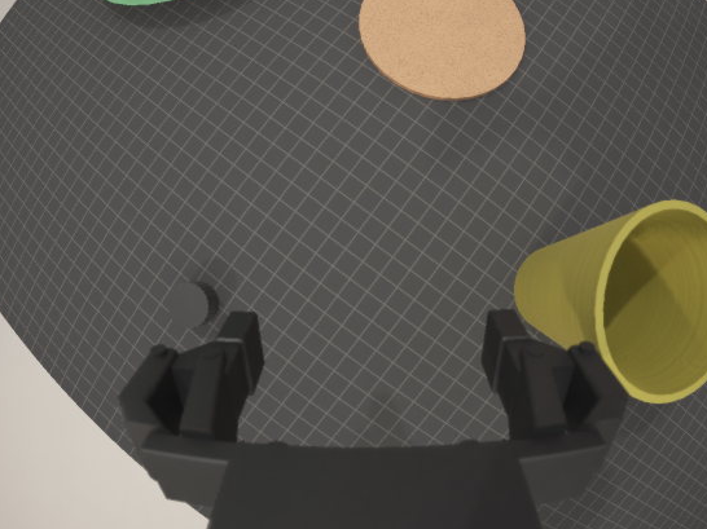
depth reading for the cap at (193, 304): 22 cm
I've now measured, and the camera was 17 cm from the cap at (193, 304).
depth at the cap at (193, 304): 17 cm
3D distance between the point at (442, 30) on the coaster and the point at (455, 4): 2 cm
